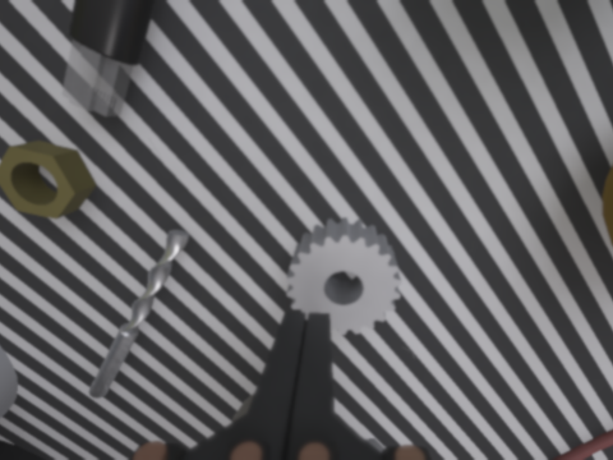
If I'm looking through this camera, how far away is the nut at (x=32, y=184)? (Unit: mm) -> about 115 mm
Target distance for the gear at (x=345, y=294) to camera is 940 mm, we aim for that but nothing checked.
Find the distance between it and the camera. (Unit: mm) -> about 114 mm
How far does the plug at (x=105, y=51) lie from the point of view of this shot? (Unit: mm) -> about 91 mm
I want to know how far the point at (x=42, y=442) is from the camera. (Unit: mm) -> about 169 mm
